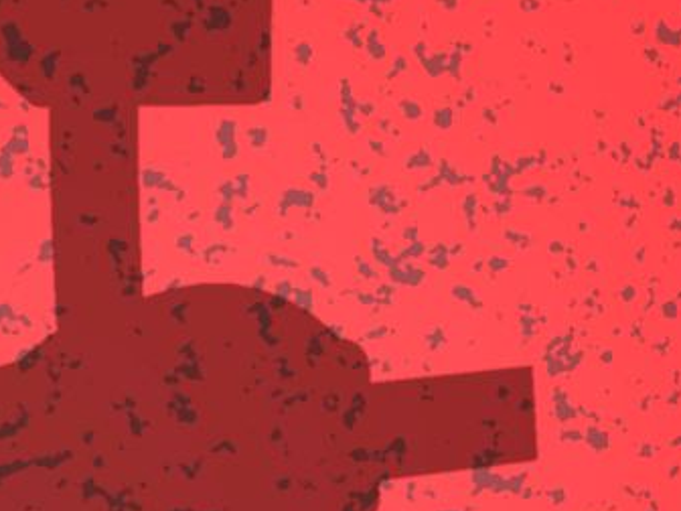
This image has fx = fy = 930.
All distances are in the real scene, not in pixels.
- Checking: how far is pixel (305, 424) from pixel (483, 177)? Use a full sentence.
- Pixel (305, 424) and pixel (483, 177) are 64 millimeters apart.
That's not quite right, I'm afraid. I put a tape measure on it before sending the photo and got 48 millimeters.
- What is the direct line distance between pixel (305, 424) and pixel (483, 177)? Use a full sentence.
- The segment joining pixel (305, 424) and pixel (483, 177) has a length of 48 millimeters.
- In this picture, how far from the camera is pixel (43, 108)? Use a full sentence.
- The range from the camera to pixel (43, 108) is 136 millimeters.
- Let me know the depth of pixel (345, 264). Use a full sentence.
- The distance from the camera to pixel (345, 264) is 144 millimeters.
